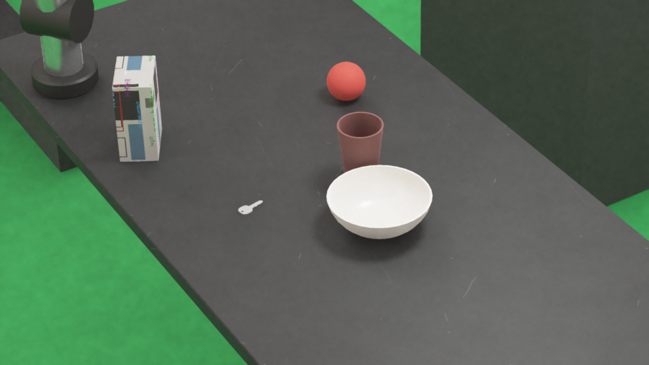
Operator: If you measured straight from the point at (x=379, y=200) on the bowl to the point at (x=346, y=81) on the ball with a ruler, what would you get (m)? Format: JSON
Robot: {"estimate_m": 0.31}
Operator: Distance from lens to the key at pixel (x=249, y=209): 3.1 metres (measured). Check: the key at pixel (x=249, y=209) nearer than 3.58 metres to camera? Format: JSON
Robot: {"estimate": true}
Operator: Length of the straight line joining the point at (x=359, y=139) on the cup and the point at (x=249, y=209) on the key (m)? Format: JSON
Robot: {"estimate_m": 0.22}
